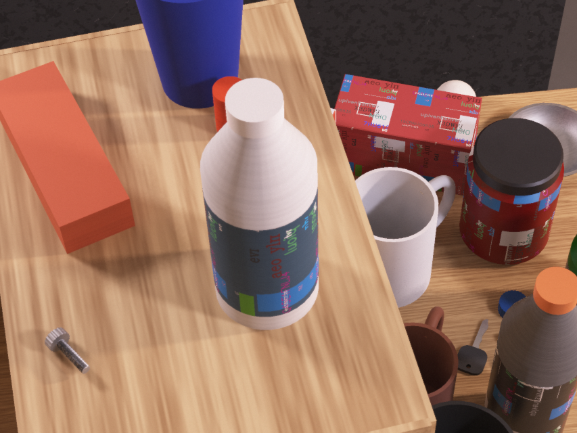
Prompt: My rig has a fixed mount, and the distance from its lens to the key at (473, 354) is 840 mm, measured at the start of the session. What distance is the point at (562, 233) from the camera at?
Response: The point at (562, 233) is at a depth of 897 mm.

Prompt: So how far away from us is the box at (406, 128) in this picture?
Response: The z-distance from the camera to the box at (406, 128) is 886 mm.

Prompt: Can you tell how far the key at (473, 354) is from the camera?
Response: The depth of the key at (473, 354) is 840 mm.

